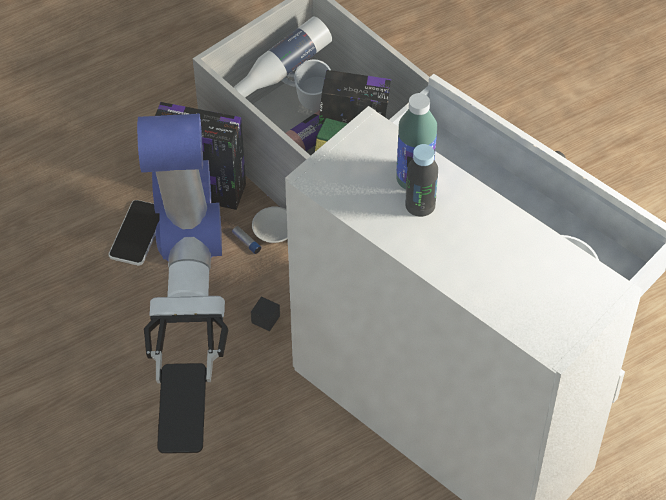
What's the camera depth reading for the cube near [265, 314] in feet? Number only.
9.6
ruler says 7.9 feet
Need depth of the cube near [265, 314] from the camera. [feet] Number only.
7.9
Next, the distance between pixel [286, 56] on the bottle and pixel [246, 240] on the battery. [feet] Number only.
1
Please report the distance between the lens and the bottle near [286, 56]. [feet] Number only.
8.3
